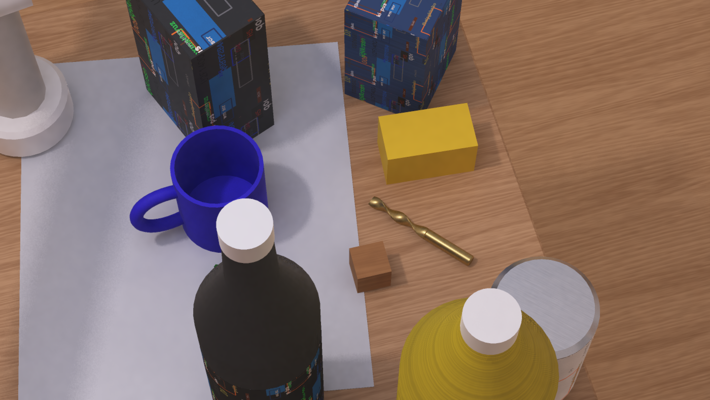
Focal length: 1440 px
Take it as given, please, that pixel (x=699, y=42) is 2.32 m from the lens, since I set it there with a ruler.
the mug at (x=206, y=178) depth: 1.21 m
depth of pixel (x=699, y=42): 2.32 m
